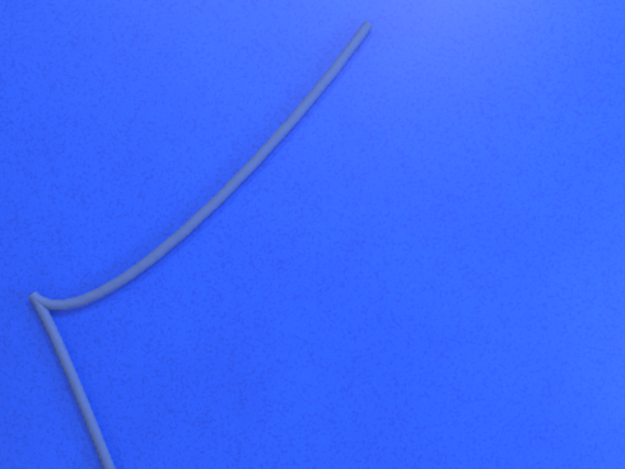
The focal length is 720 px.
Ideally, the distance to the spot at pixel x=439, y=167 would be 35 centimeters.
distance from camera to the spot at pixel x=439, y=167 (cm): 43.2
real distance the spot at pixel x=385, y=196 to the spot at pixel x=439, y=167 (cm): 3.6
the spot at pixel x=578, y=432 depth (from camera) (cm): 42.7
